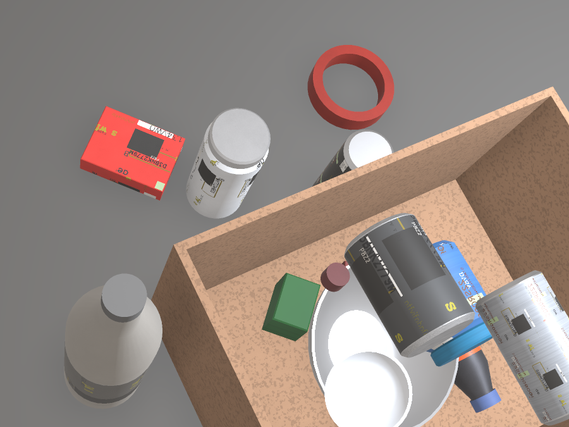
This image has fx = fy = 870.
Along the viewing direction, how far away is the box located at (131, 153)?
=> 35.9 inches
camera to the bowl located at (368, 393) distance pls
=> 32.4 inches
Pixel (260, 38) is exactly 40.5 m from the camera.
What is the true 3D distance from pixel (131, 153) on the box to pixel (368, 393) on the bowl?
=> 13.6 inches
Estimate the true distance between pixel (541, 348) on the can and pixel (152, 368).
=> 14.8 inches
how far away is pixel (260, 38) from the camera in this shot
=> About 40.5 inches, going by the photo. Is 40.5 m a typo?
